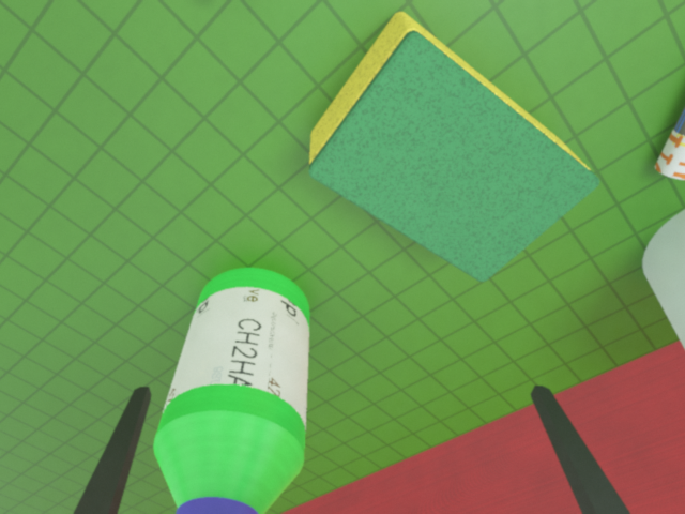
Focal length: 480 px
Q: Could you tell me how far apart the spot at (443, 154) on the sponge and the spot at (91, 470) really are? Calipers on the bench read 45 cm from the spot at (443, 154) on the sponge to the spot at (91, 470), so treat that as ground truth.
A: 45 cm
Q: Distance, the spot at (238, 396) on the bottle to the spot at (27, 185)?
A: 17.5 cm
